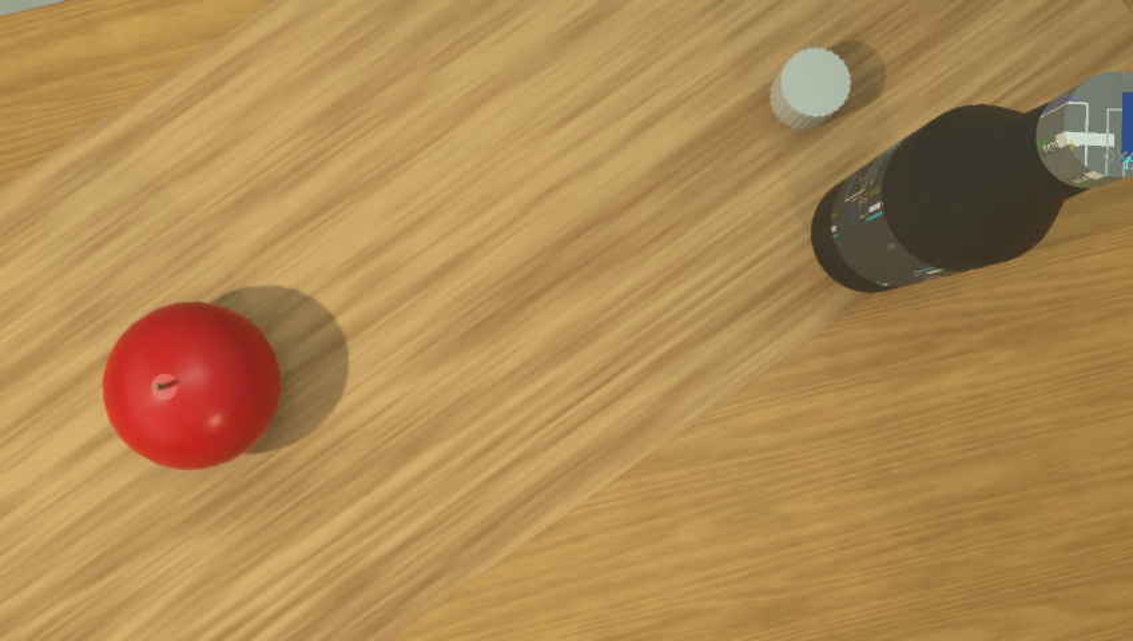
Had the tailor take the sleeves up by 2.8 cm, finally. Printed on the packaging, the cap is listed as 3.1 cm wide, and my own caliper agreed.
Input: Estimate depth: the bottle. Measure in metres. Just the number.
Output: 0.28
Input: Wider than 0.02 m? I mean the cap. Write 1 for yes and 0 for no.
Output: 1
